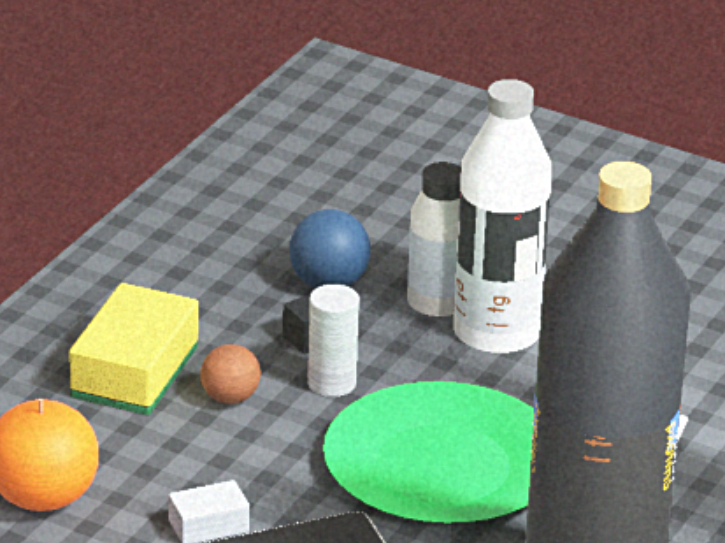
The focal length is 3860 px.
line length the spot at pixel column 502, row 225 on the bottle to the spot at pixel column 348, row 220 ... 14 cm.
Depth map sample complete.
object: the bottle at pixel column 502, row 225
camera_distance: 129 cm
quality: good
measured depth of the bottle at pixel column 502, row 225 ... 129 cm.
